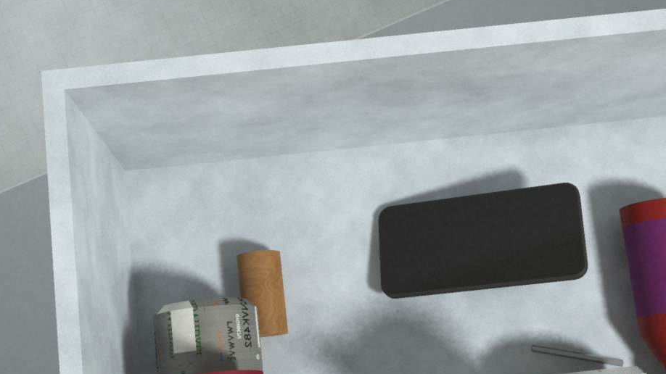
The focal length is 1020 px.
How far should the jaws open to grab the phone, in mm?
75
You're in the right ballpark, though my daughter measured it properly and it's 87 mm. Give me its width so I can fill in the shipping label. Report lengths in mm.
87
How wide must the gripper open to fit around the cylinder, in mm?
39
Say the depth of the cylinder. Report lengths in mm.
896
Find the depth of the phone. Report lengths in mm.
896
